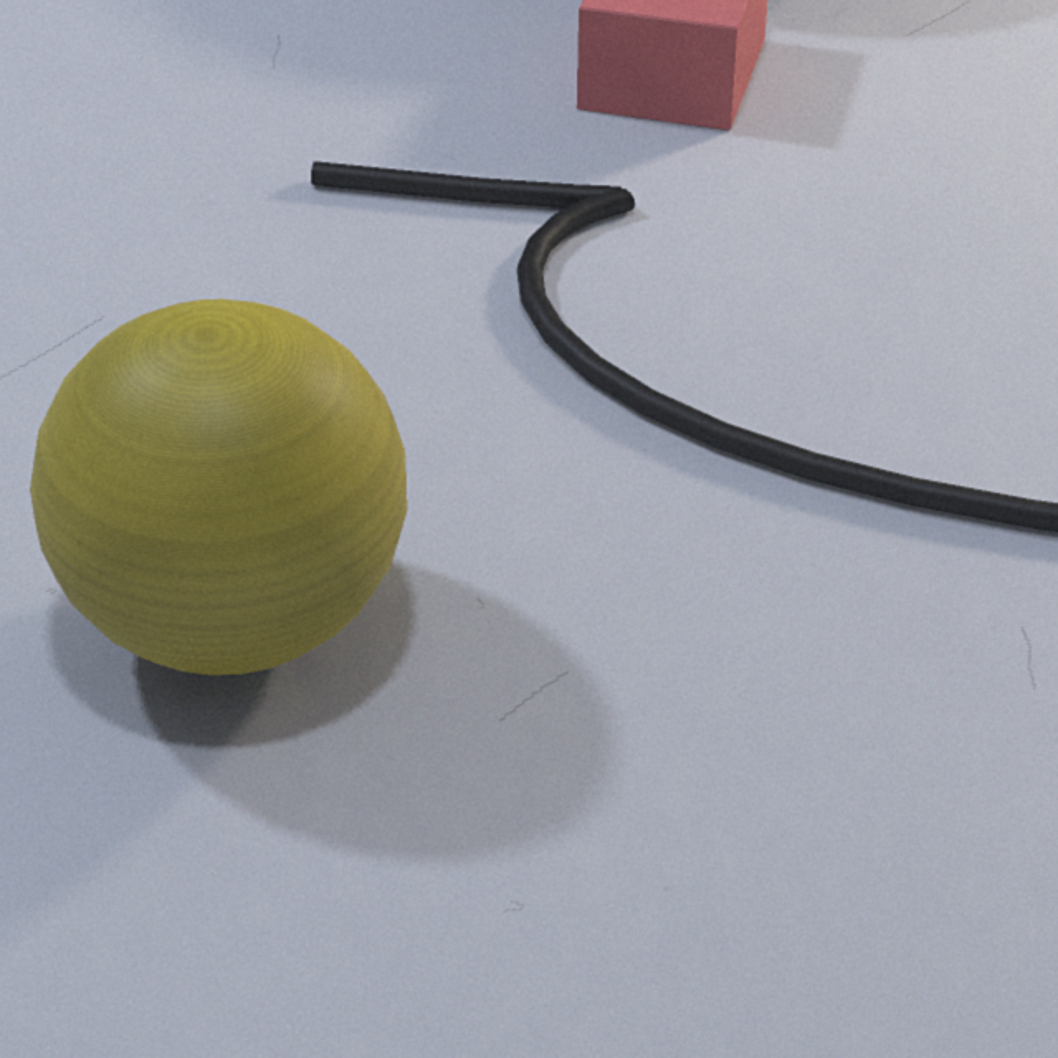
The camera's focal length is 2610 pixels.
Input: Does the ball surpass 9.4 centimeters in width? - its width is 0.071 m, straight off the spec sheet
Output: No.
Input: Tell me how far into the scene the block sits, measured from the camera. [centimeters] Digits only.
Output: 66.8
